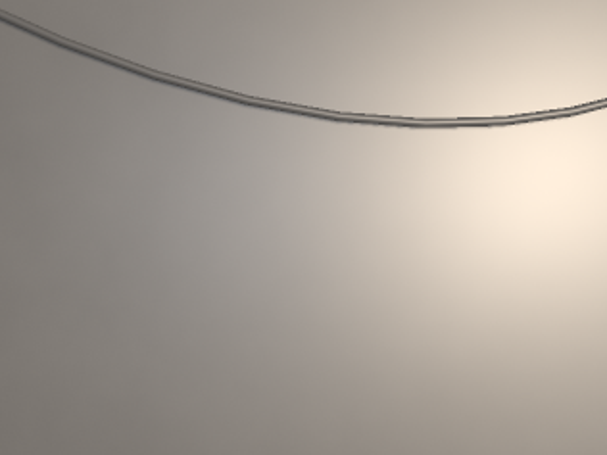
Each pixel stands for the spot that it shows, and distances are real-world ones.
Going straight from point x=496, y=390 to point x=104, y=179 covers 0.16 m.
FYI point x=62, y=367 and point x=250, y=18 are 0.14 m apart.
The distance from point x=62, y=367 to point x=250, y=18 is 0.14 m.
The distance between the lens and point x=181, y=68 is 0.27 m.
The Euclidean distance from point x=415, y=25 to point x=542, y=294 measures 0.11 m.
